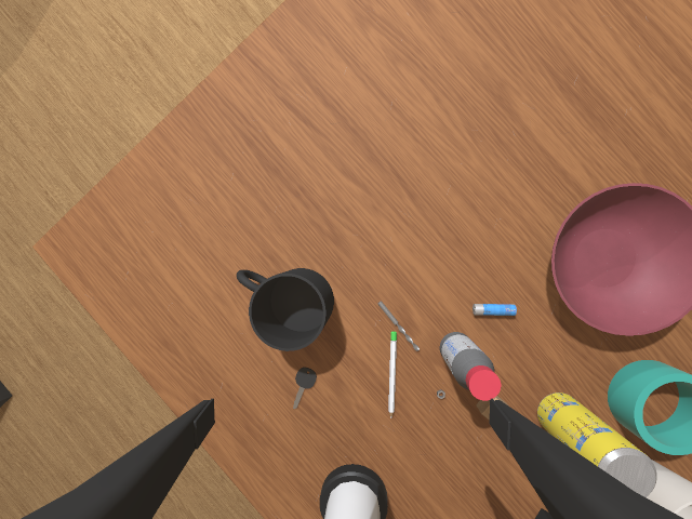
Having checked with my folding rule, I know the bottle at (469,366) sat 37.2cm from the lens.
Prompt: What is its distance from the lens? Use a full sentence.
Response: The camera sees the bottle at (469,366) at a depth of 37.2cm.

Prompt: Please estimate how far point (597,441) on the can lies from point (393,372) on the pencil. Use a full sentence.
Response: As the crow flies, point (597,441) on the can to point (393,372) on the pencil is 22.2cm.

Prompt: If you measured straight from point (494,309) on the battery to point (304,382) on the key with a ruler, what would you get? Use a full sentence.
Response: The vector from point (494,309) on the battery to point (304,382) on the key has a length of 26.4cm.

